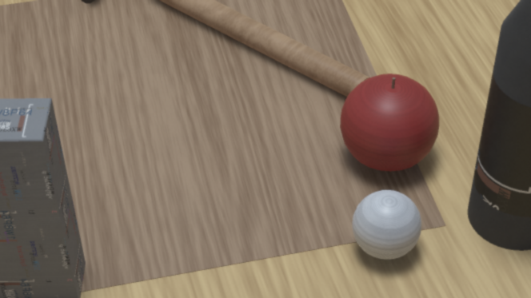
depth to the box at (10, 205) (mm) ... 735
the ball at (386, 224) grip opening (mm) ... 53
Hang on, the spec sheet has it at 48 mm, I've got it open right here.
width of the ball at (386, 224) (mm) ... 48
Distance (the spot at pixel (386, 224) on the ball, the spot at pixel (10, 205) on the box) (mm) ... 252
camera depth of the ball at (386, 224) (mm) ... 740
